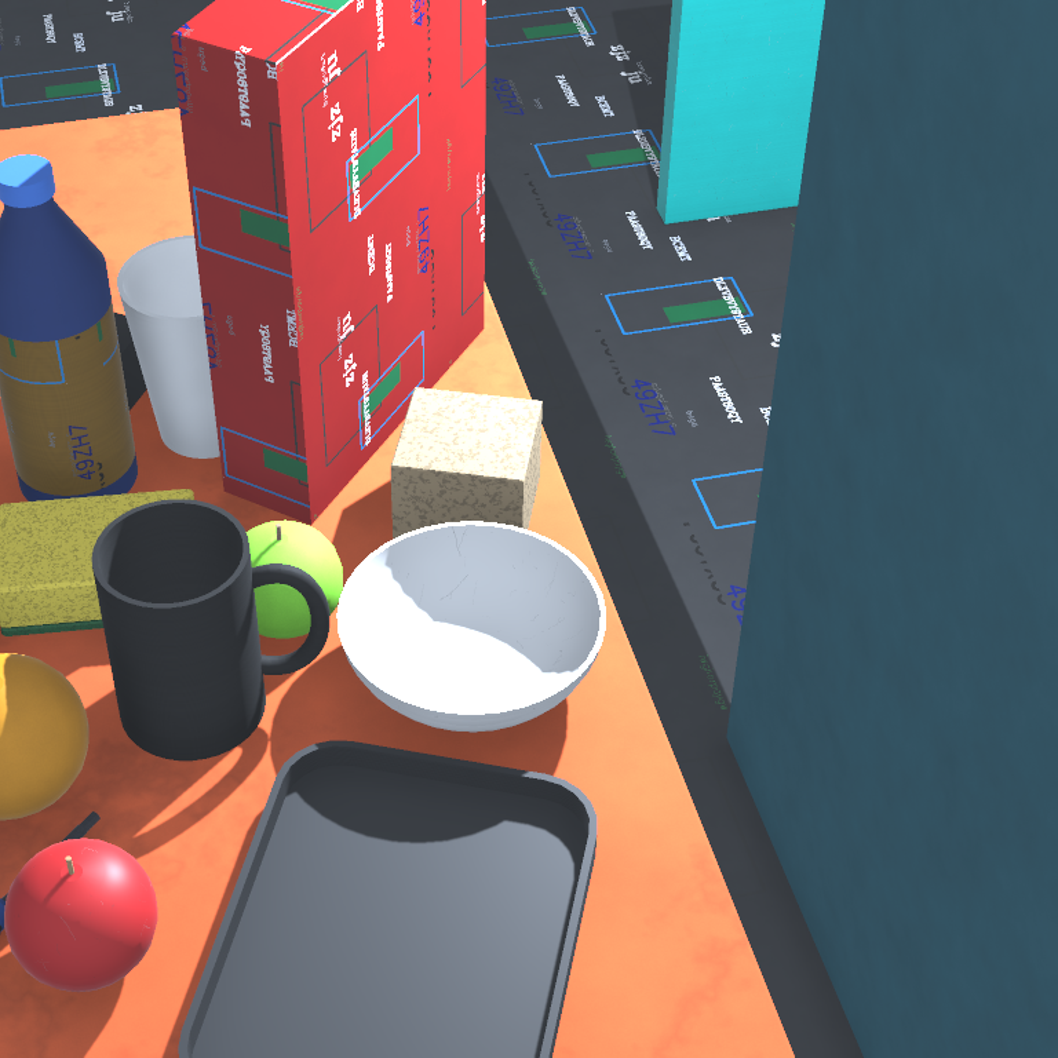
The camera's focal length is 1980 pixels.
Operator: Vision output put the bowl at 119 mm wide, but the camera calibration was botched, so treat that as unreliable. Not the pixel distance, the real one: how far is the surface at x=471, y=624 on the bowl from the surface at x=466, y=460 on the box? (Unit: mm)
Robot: 91
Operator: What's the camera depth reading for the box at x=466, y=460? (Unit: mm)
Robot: 1086
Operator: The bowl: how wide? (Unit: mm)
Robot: 138
